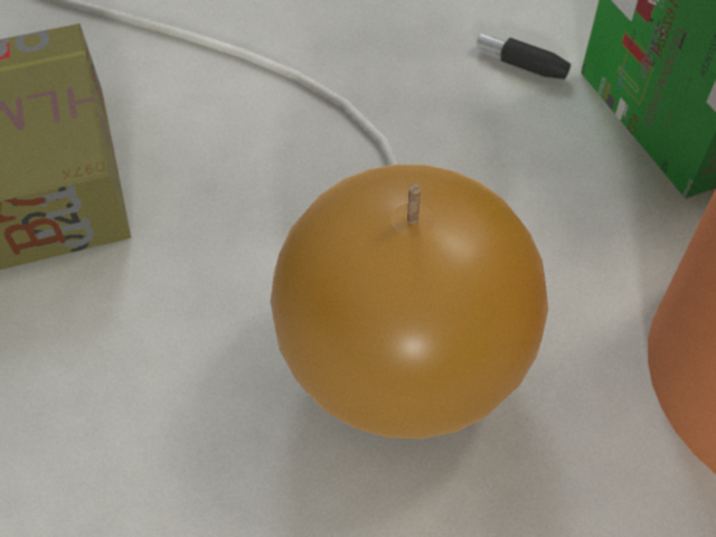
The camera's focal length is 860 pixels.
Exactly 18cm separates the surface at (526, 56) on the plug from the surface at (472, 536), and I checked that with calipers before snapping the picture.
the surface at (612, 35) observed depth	29cm
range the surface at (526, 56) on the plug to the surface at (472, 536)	18cm
